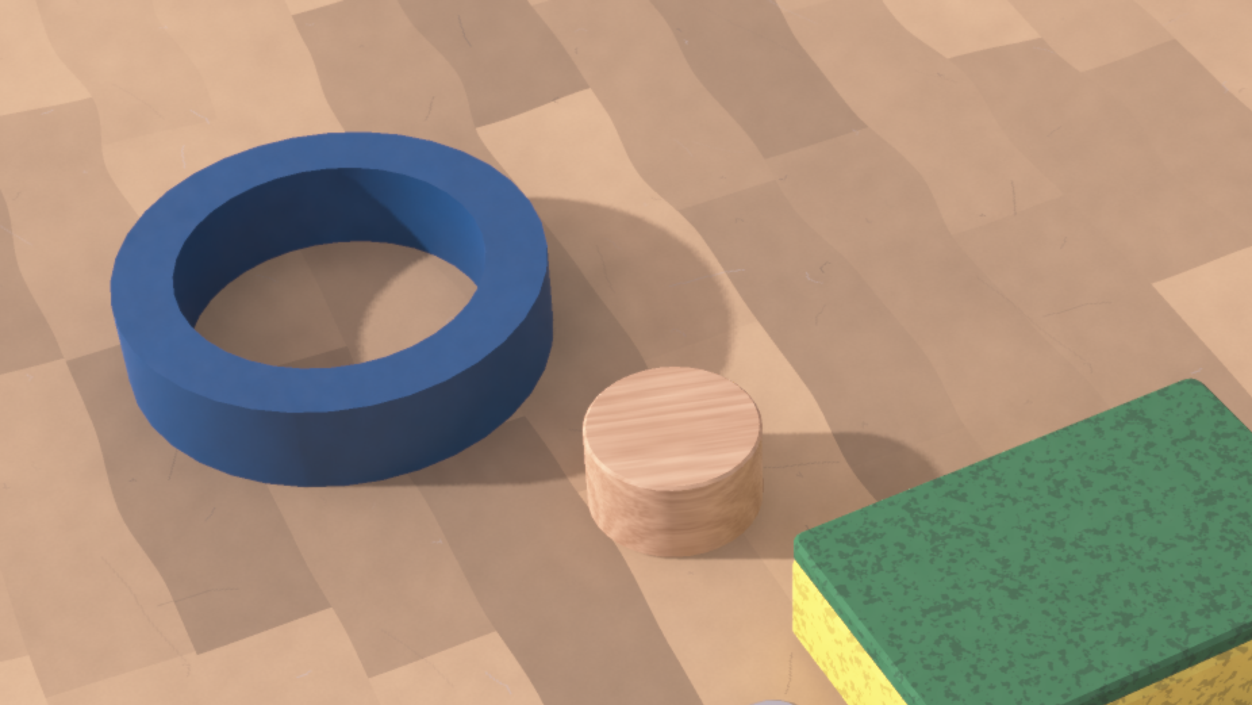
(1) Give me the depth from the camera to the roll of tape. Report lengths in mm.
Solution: 582 mm
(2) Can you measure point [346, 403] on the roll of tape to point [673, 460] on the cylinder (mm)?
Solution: 77 mm
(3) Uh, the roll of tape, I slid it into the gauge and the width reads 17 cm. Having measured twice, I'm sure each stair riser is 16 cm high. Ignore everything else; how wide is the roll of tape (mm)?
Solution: 170 mm
